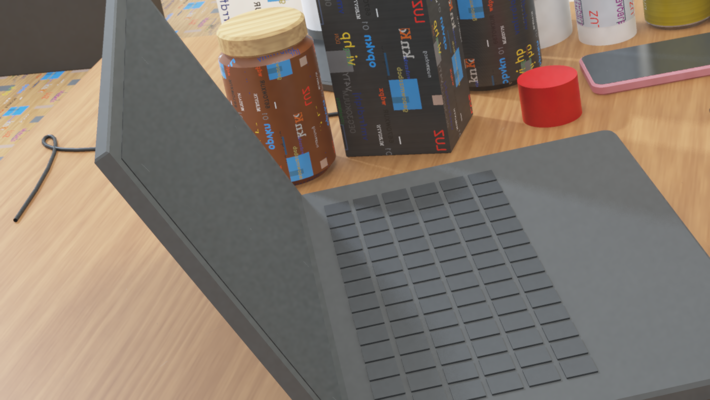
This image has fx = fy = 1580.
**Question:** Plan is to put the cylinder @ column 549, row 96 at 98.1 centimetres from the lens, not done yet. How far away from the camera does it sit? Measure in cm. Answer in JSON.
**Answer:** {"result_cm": 109.3}

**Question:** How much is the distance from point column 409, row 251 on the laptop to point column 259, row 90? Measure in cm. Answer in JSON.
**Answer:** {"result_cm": 18.2}

